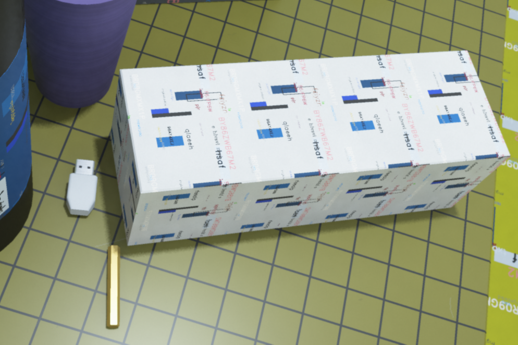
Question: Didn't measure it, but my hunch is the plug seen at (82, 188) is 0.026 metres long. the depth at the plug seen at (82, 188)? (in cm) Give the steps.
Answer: Actual span ~ 3.2 cm
Opposite edges: (79, 215), (85, 160)
Span in pixels = sqrt((85 - 79)**2 + (215 - 160)**2) = 55 px
Focal length ~ 740 px
Distance from the camera = focal length * actual span / span in pixels = 740 * 3.2 / 55 = 43.1 cm
